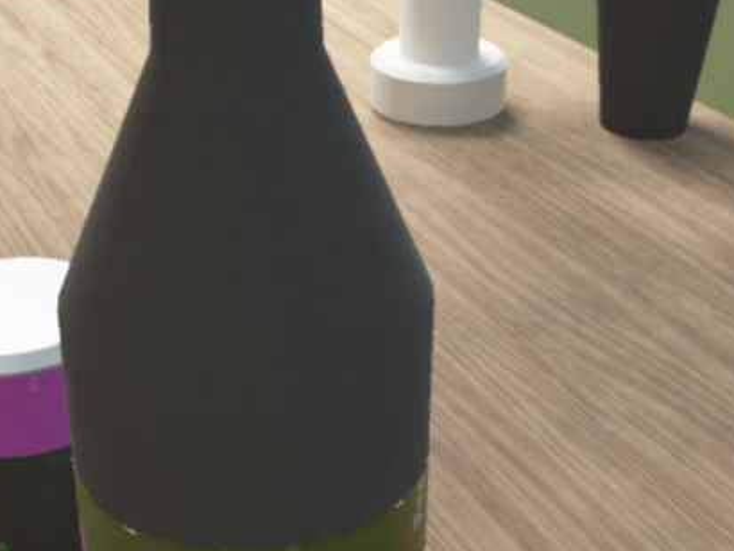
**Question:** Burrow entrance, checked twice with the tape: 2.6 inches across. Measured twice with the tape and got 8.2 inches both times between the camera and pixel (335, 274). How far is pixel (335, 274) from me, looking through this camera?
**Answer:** 8.2 inches

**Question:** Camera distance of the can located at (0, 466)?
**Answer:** 12.8 inches

